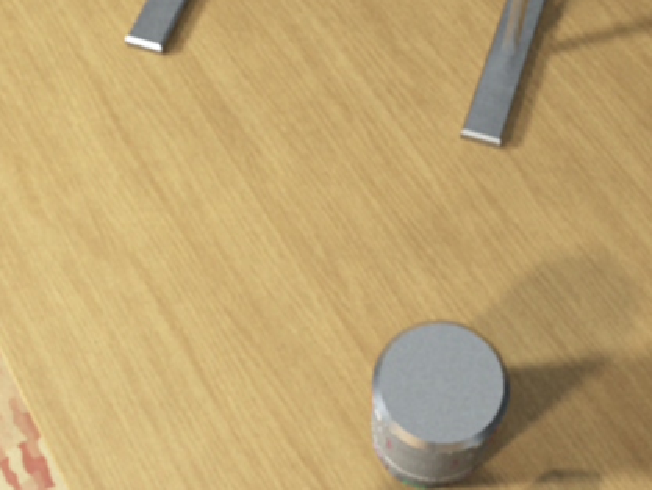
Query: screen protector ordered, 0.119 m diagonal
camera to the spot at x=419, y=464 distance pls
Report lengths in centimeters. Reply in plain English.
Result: 49.8 cm.
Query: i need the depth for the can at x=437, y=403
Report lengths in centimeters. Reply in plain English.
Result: The depth is 47.4 cm.
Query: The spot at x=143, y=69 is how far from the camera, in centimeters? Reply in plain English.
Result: About 71.1 cm from the camera.
